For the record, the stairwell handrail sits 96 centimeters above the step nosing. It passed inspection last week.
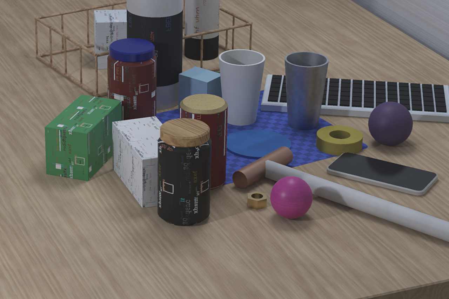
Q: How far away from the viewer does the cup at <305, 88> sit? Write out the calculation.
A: Actual size ≈ 5.7 cm
Endpoints: (286, 87), (323, 93)
Apparent size = √((323 − 286)² + (93 − 87)²) = 37 px
Focal length ≈ 1340 px
Distance from the camera = focal length × actual size ÷ apparent size = 1340 × 5.7 ÷ 37 = 206.4 cm
